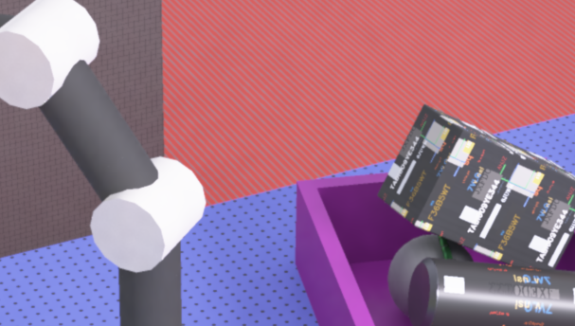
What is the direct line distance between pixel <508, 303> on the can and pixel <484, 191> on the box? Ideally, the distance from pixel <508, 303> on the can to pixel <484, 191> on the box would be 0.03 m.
approx. 0.09 m

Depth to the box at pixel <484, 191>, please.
approx. 1.52 m

